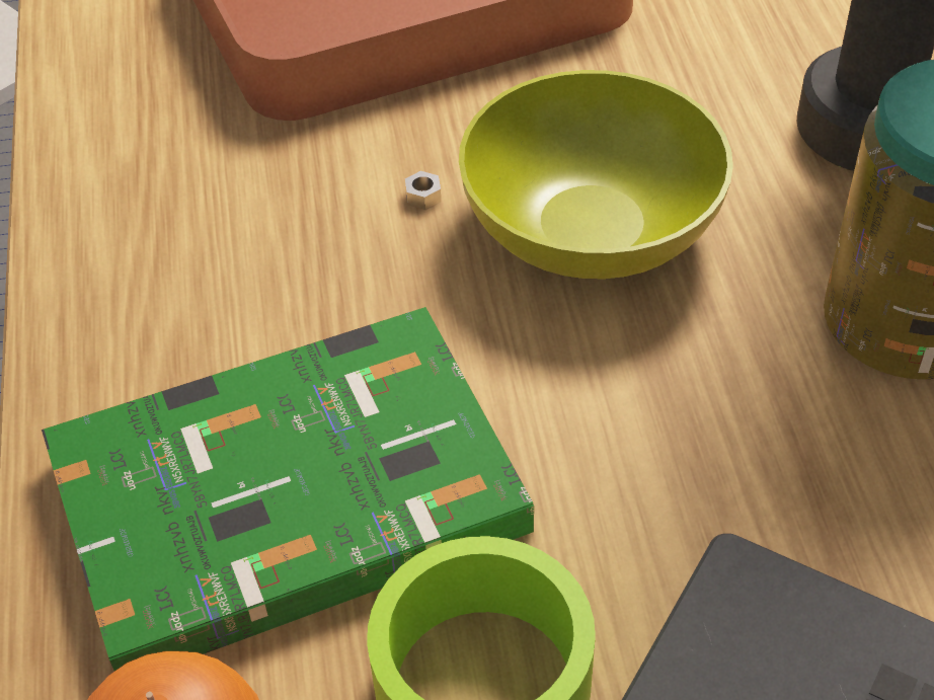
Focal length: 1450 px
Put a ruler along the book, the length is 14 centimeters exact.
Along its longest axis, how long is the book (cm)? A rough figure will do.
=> 14 centimeters.
